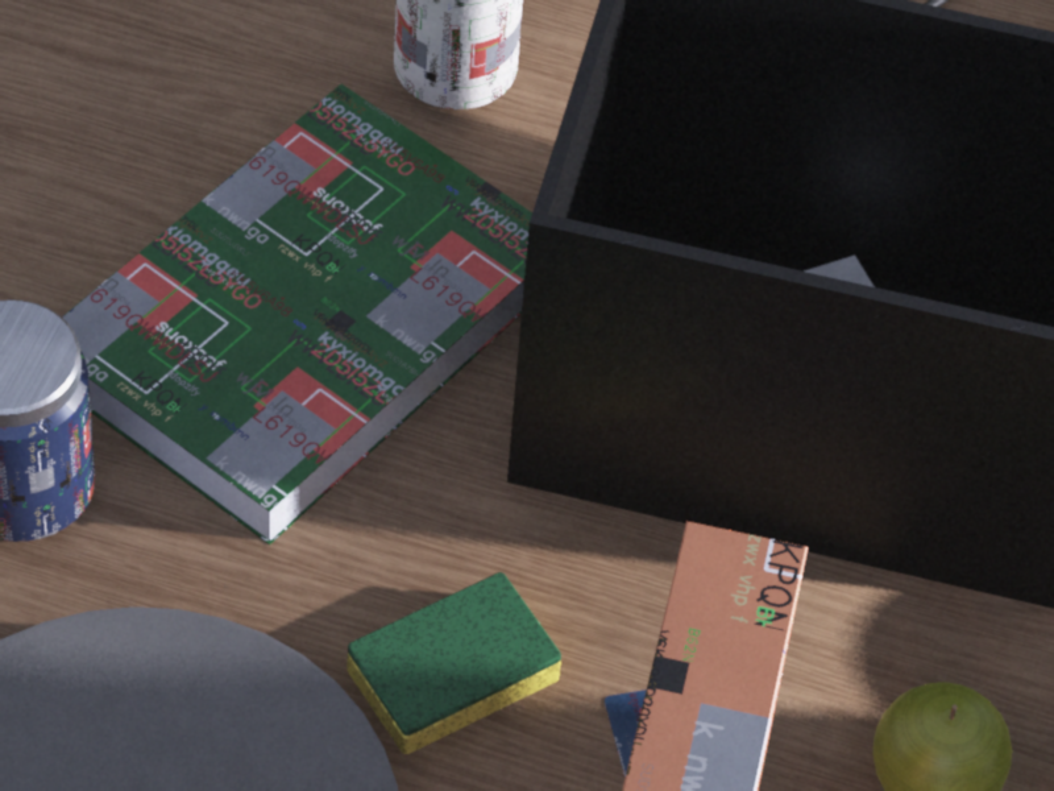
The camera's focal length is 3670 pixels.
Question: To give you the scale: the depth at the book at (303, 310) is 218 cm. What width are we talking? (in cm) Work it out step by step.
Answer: Depth = 218.0 cm (as stated)
Edges: (206, 197), (408, 418)
Size in the image = √((408 − 206)² + (418 − 197)²) = 299 px
Real size = depth × size in the image ÷ focal length = 218.0 × 299 ÷ 3670 = 17.8 cm
